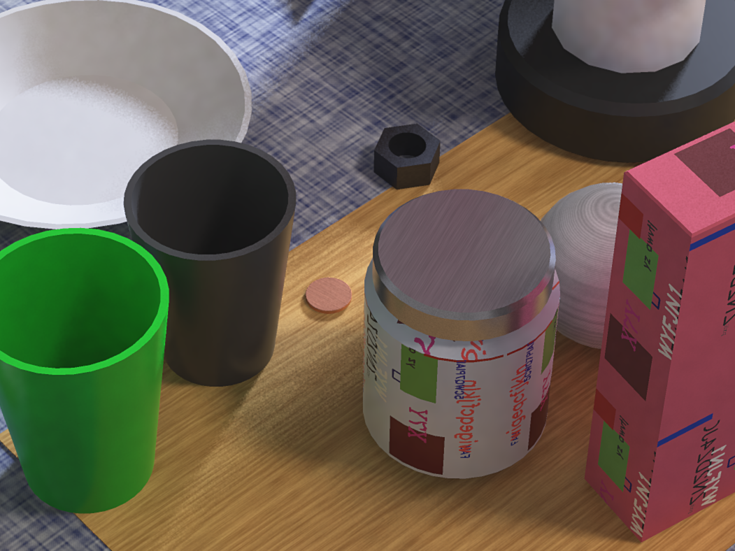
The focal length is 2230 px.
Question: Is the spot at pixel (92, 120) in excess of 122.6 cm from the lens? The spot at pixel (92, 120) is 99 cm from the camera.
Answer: No.

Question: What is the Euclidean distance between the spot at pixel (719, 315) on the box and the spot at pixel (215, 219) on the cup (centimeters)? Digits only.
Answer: 22.4

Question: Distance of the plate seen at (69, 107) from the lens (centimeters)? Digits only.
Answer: 99.6

